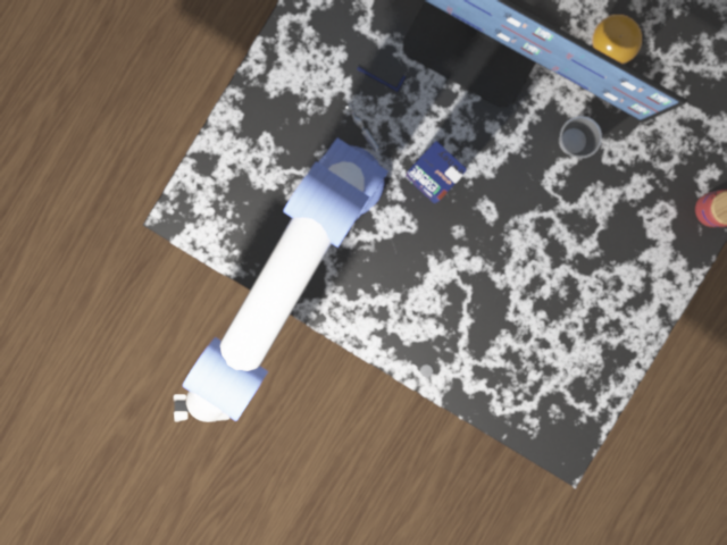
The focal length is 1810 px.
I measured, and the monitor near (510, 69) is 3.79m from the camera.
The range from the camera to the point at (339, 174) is 3.47m.
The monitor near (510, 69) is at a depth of 3.79m.
